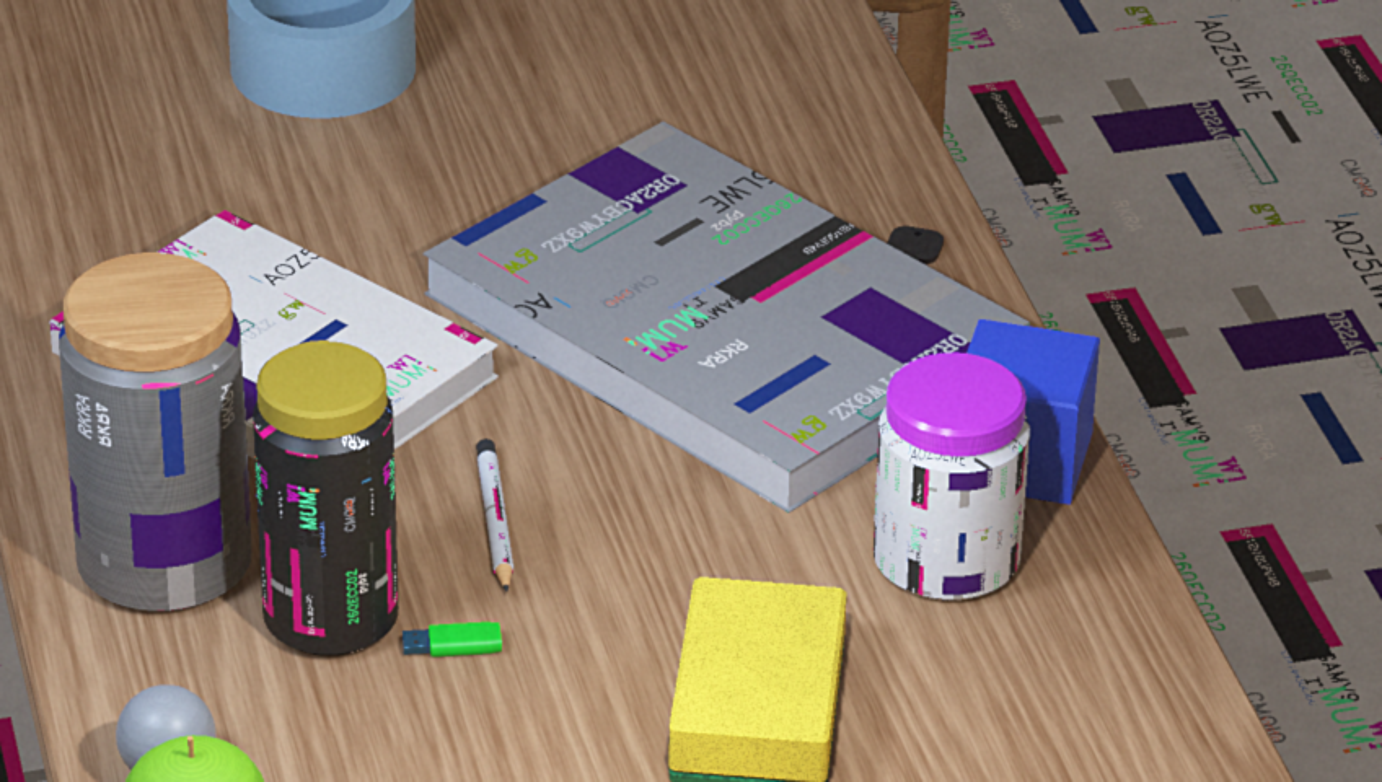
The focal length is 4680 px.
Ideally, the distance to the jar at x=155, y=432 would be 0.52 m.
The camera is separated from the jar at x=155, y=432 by 2.05 m.
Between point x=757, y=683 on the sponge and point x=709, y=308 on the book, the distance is 0.29 m.
